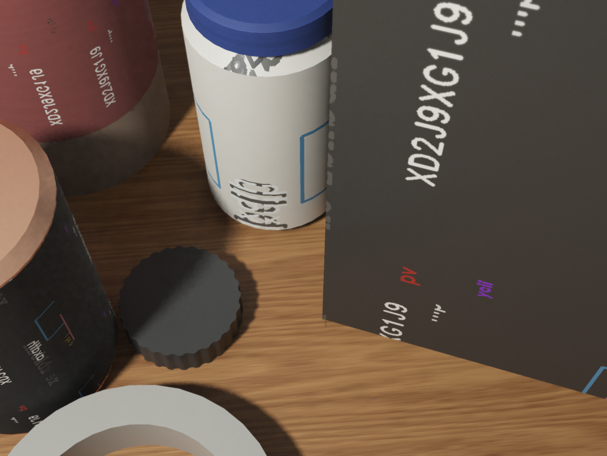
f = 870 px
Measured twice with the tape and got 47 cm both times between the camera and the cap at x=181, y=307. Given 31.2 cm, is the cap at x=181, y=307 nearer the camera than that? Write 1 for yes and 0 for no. 0
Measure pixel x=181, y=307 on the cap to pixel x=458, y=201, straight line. ~18.1 cm
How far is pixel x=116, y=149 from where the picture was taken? ~51.1 cm
